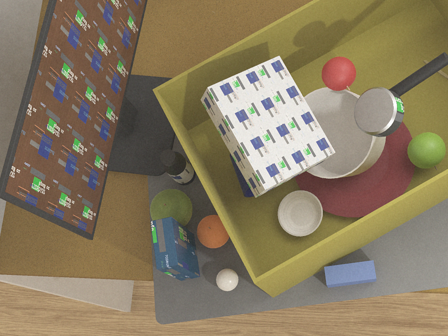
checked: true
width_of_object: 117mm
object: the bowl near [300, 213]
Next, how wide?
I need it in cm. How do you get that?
Real size ≈ 11.7 cm, as given
There's nothing to calculate: the width is 11.7 cm.
